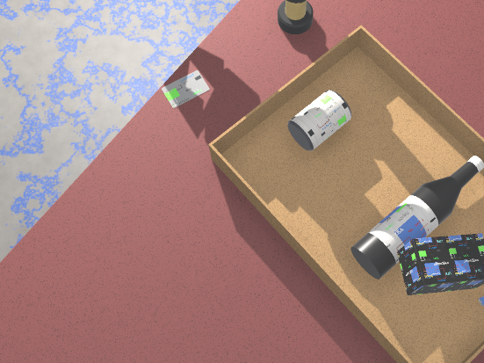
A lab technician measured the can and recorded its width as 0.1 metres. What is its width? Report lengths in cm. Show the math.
Actual size ≈ 10.0 cm (your figure)
So the width is 10.0 cm.
